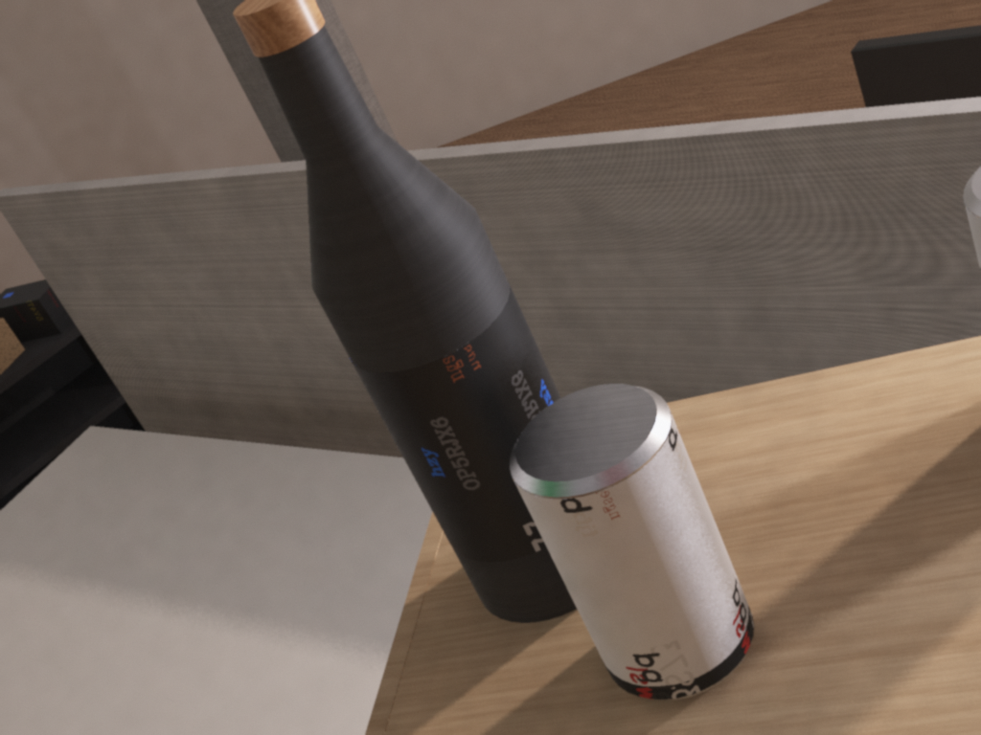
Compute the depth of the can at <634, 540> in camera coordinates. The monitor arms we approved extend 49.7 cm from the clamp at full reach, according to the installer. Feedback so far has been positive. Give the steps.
True size ≈ 6.4 cm
Edge pixels: (562, 578), (708, 508)
Size in the image = √((708 − 562)² + (578 − 508)²) = 162 px
Focal length ≈ 1360 px
Depth = focal length × true size / size in the image = 1360 × 6.4 / 162 = 53.7 cm
